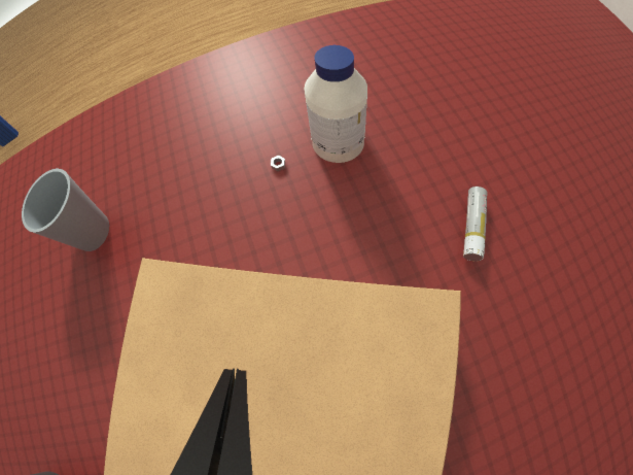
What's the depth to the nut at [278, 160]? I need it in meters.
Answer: 0.34
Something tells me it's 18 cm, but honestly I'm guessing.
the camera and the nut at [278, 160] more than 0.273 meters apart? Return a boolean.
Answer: true
